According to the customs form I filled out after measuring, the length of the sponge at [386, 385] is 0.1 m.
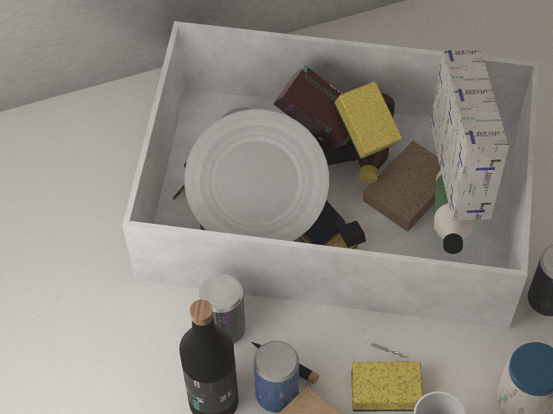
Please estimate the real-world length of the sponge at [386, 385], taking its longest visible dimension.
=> 0.1 m
